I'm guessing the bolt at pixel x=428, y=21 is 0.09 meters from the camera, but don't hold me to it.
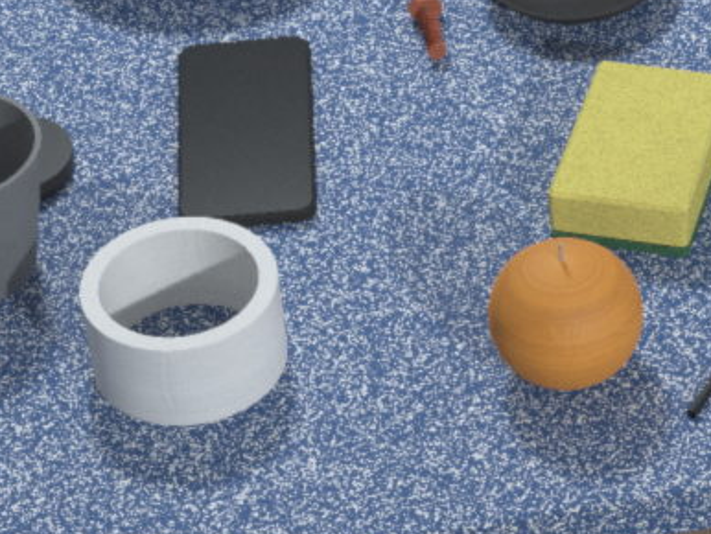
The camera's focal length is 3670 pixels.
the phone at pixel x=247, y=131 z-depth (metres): 1.86
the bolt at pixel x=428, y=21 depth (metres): 1.91
